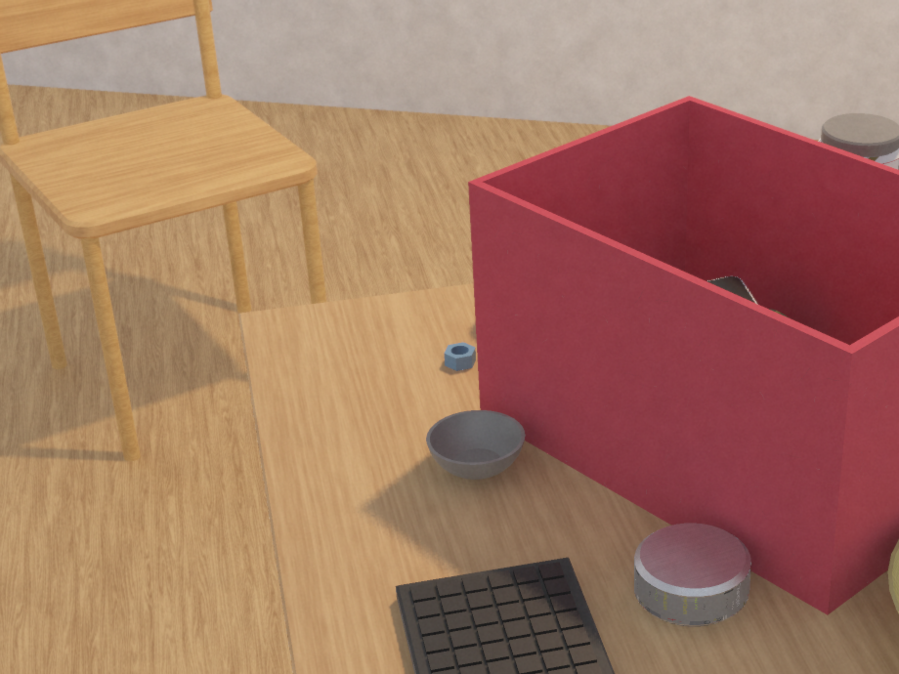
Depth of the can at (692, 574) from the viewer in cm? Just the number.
112.6
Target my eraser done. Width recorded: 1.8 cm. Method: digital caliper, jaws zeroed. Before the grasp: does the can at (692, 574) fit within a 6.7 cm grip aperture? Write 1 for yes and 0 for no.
0
